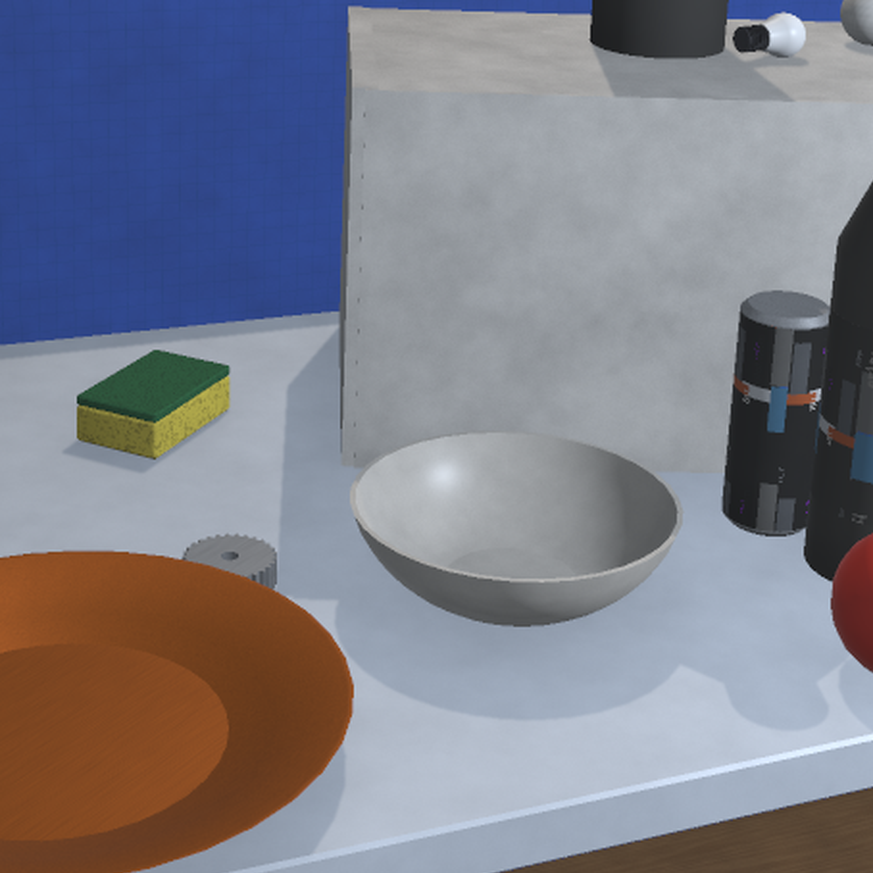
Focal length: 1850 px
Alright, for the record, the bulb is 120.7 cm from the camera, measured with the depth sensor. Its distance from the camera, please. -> 120.7 cm
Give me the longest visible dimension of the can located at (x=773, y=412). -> approximately 14.5 cm
